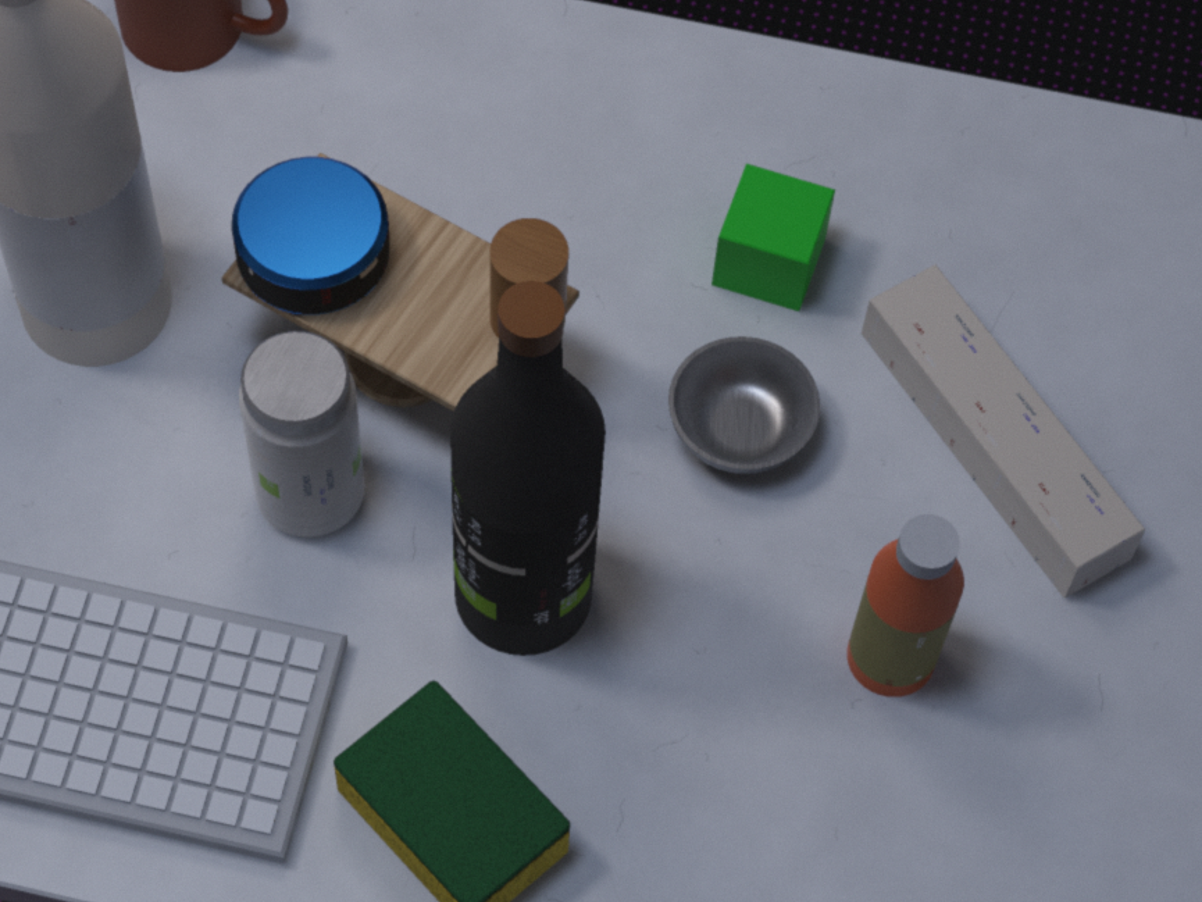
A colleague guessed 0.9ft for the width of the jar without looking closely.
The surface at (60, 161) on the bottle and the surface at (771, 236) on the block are 1.3ft apart.
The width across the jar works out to 0.2ft.
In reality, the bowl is 0.3ft wide.
